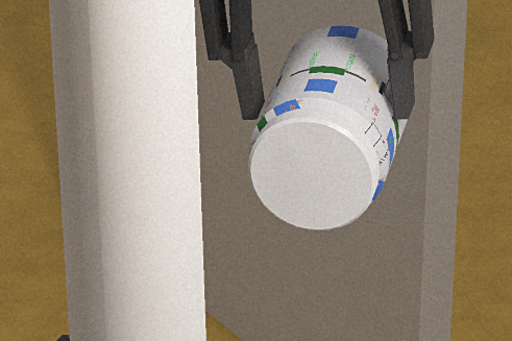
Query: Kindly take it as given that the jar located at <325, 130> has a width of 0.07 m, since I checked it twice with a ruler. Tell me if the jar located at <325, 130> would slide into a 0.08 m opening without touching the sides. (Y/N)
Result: Y.
